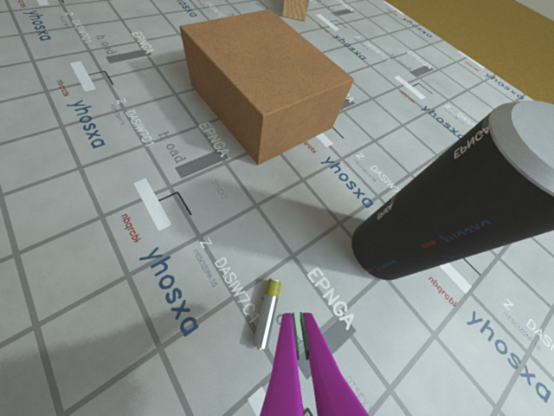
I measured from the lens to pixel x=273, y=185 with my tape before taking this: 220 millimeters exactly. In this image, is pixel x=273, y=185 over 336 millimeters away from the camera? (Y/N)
N
